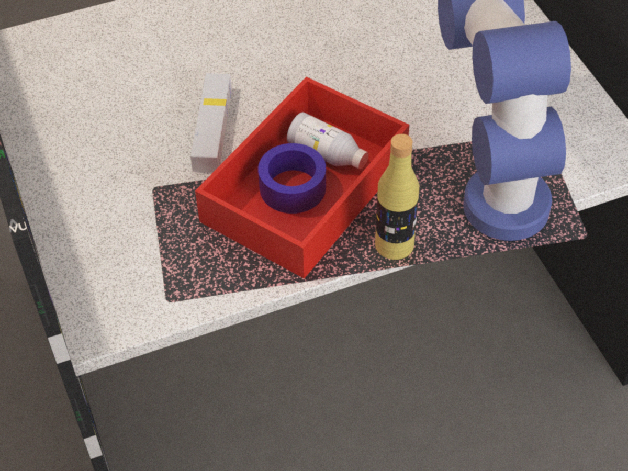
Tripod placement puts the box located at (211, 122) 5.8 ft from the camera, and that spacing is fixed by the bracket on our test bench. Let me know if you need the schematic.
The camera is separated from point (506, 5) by 5.3 ft.
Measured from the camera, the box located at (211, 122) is 5.8 ft away.
